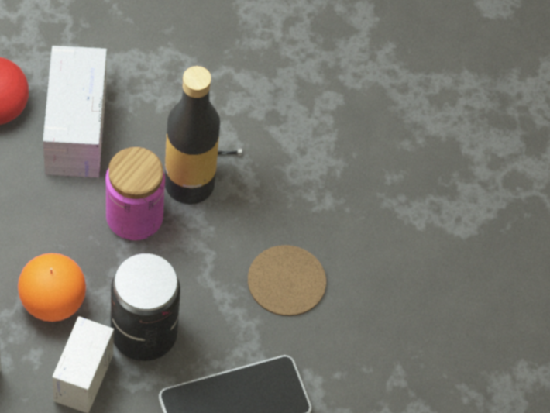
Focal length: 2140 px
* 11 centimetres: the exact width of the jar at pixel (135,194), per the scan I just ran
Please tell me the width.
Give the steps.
Physical span ~ 11.0 cm, as given
Answer: 11.0 cm
